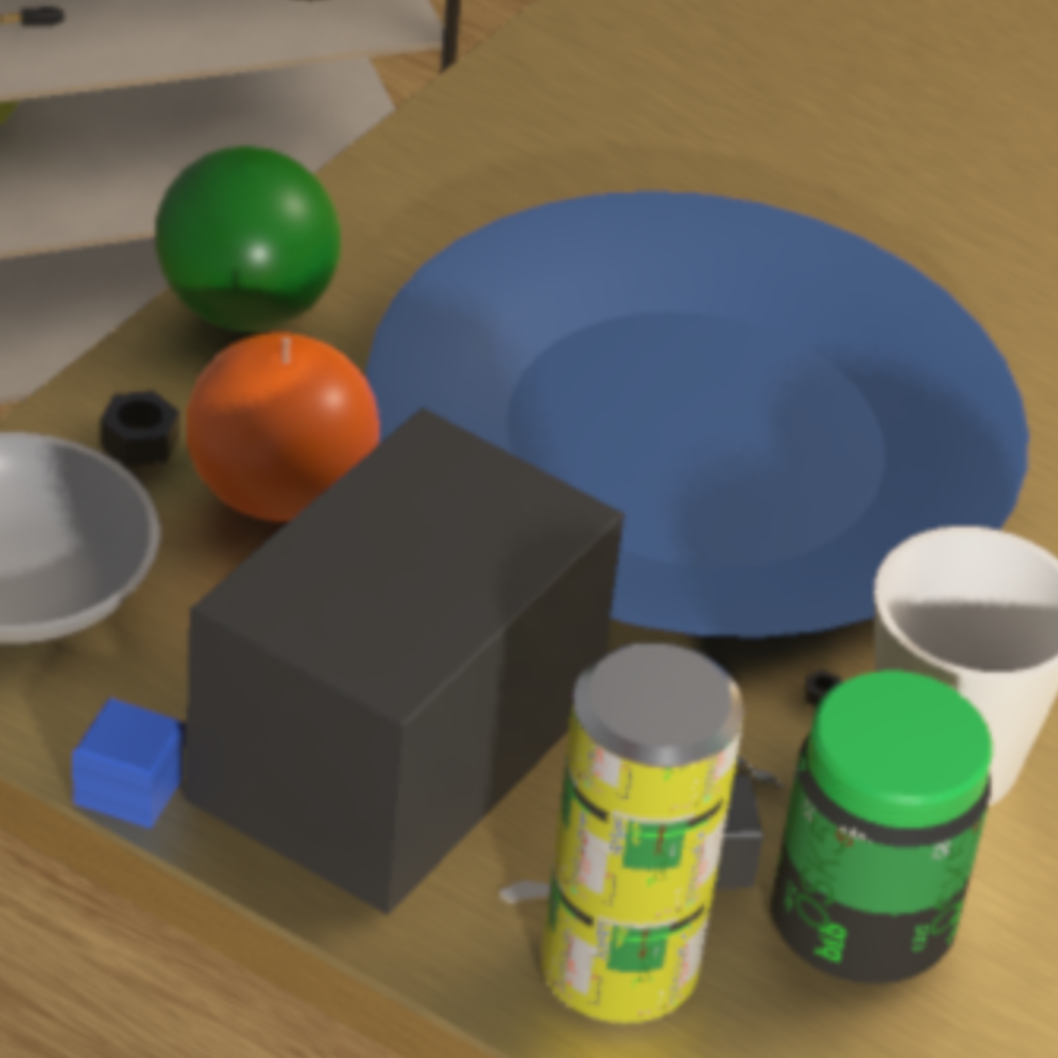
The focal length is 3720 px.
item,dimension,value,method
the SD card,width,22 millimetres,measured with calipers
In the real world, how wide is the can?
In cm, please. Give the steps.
Depth ≈ 117.9 cm
Endpoints: (560, 823), (717, 843)
Size in the image = √((717 − 560)² + (843 − 823)²) = 158 px
Physical size = depth × size in the image / focal length = 117.9 × 158 / 3720 = 5.0 cm
